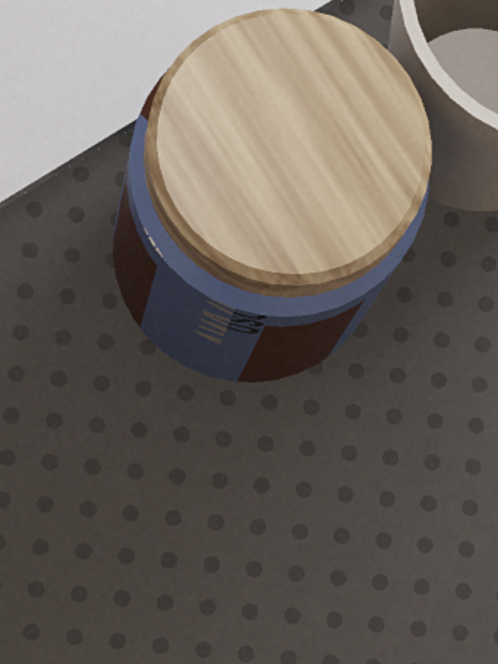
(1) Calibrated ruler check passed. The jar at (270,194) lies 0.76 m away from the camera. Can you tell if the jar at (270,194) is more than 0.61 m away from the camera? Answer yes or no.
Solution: Yes
